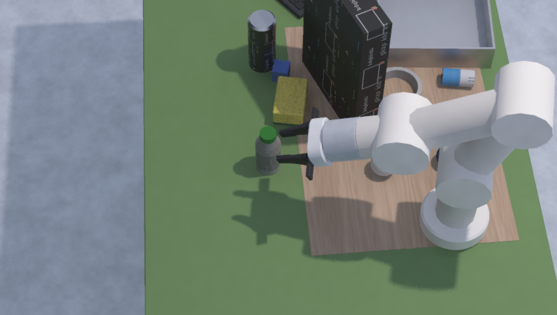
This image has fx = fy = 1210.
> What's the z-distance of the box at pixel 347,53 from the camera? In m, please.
Roughly 2.12 meters from the viewpoint.
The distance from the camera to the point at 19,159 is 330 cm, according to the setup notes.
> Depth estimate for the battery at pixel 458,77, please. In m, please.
2.43 meters.
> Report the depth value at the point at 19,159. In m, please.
The stated value is 3.3 meters.
